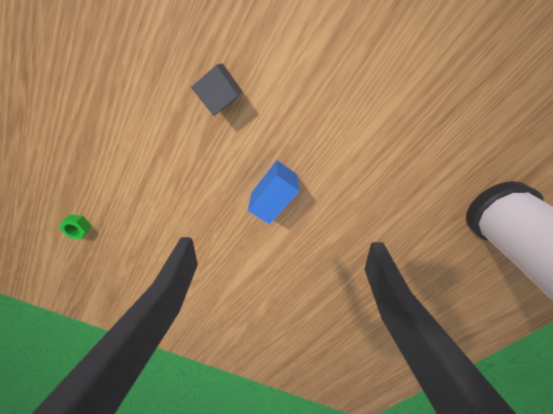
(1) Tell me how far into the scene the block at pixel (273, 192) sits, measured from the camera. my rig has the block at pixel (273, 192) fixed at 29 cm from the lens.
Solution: 29 cm.
